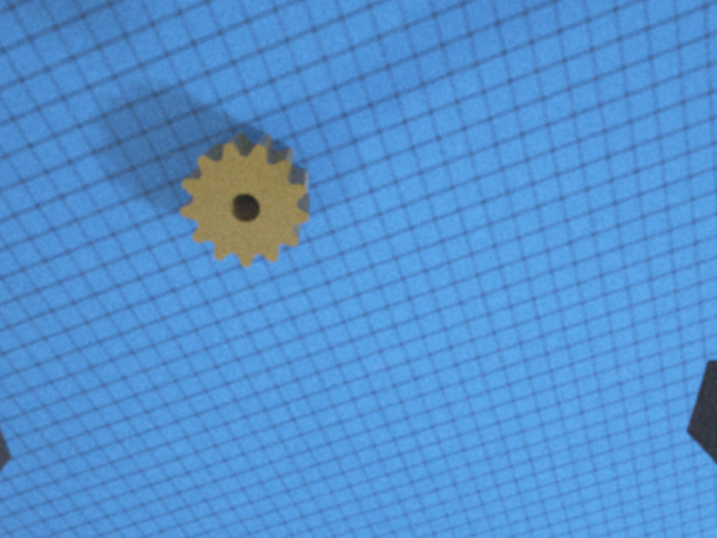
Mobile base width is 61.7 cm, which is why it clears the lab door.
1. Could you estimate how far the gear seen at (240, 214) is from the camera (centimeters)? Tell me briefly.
The camera is 13.6 cm from the gear seen at (240, 214).
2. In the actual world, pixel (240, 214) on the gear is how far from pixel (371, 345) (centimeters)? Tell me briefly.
Roughly 6.8 cm in a straight line.
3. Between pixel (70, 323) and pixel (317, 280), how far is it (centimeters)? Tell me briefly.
Somewhere around 8.4 cm.
